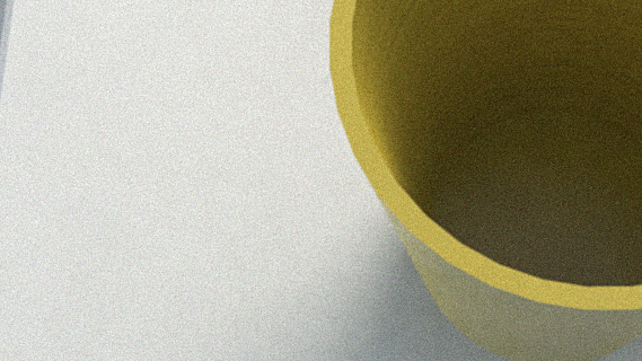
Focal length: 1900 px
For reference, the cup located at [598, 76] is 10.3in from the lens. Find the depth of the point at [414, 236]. 7.5in
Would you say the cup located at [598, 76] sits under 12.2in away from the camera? yes
